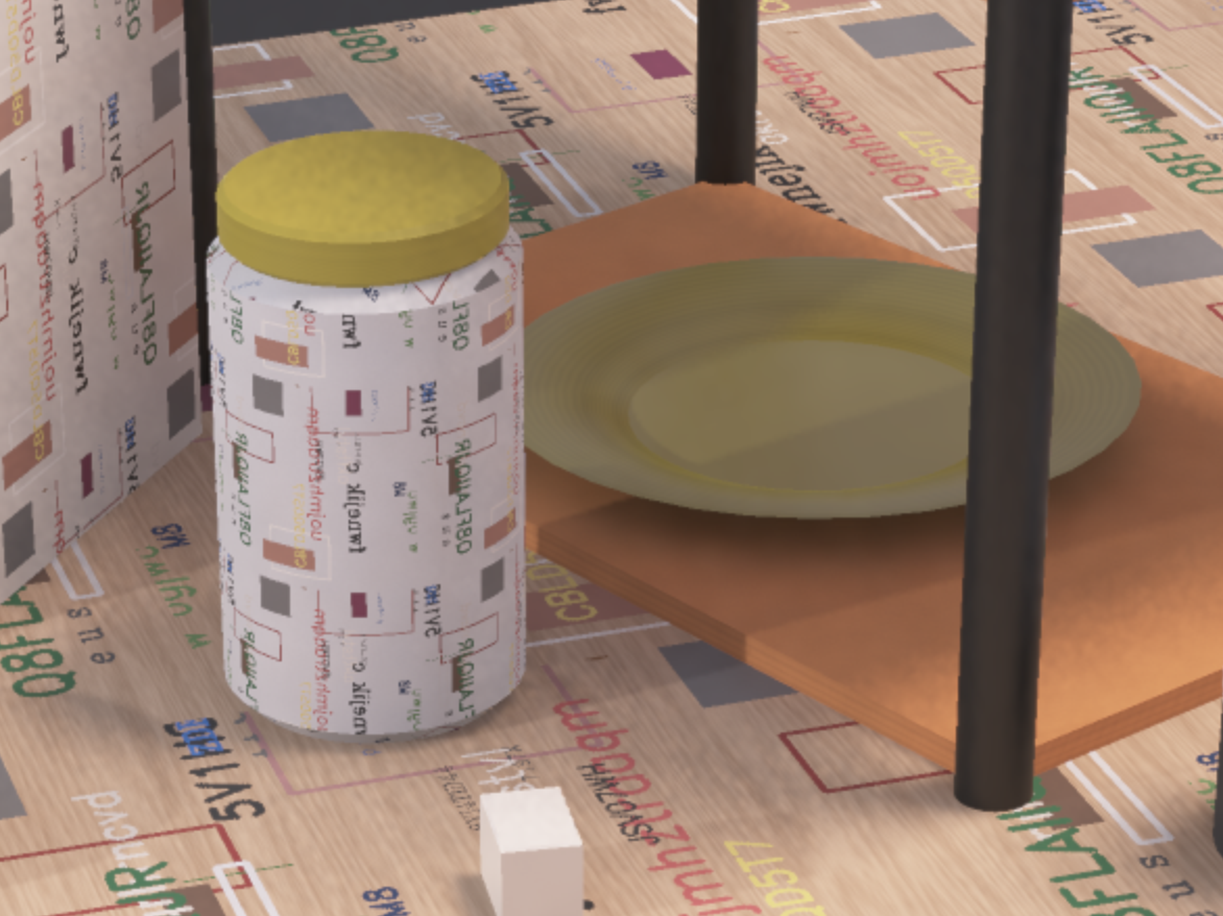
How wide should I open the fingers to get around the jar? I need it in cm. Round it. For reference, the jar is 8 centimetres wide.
8

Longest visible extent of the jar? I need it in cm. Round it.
16

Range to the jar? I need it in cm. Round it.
120

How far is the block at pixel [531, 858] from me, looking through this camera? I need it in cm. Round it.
115

